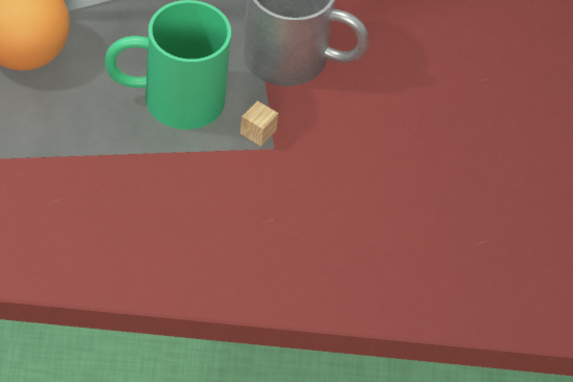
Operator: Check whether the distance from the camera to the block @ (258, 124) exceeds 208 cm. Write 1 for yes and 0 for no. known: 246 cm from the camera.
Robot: 1
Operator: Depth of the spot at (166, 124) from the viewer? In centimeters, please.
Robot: 249
